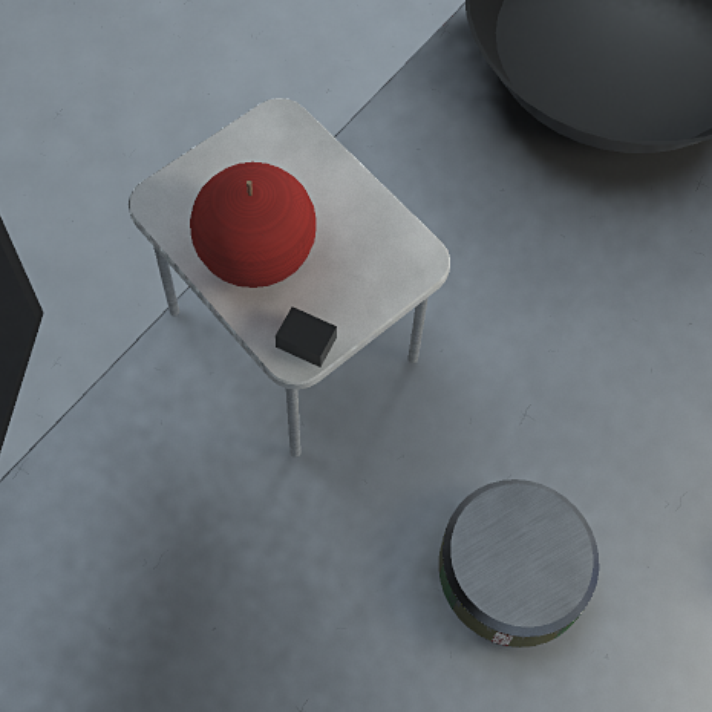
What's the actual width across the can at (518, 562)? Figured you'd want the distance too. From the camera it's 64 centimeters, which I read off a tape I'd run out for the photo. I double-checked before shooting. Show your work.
Depth = 64.0 cm, as given
Opposite edges: (459, 504), (575, 620)
Span in the image = √((575 − 459)² + (620 − 504)²) = 164 px
Focal length ≈ 1190 px
True span = depth × span in the image / focal length = 64.0 × 164 / 1190 = 8.8 cm
